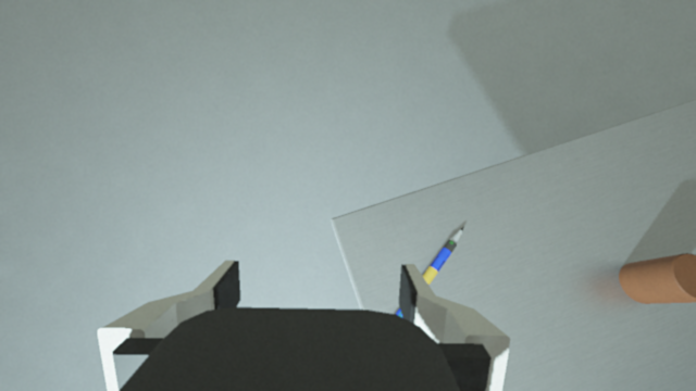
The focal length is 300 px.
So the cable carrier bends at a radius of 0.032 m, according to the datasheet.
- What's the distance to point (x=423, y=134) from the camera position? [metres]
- Around 1.427 m.
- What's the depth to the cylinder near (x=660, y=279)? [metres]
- That's 0.256 m.
